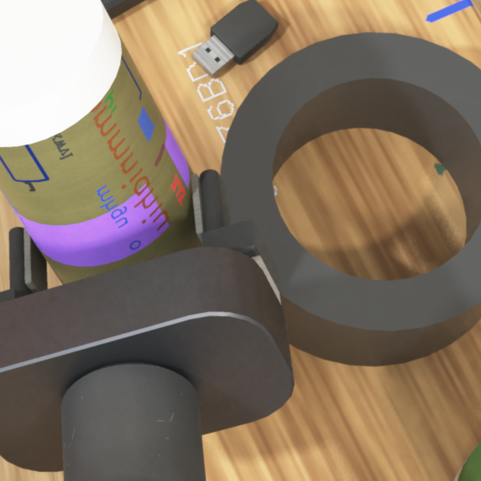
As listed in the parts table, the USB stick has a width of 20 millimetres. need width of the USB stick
20 millimetres
